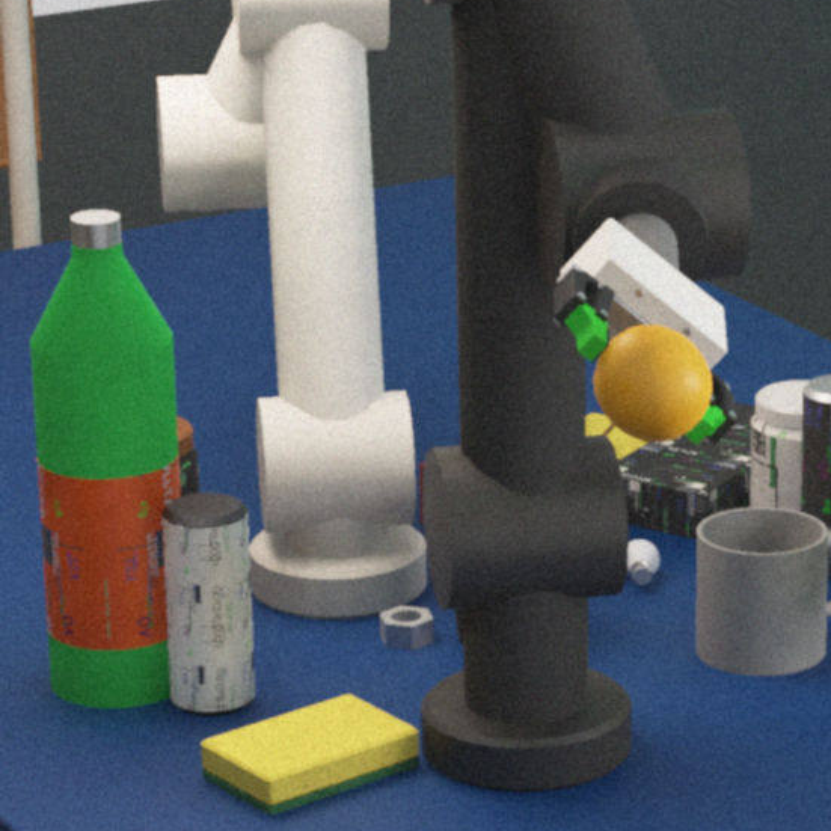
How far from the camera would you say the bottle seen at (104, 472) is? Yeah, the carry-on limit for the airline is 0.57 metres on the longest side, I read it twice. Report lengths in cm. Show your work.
Actual size ≈ 31.7 cm
Endpoints: (95, 210), (119, 705)
Size in pixels = sqrt((119 - 95)^2 + (705 - 210)^2) = 496 px
Focal length ≈ 3940 px
Distance = focal length * actual size / size in pixels = 3940 * 31.7 / 496 = 251.8 cm
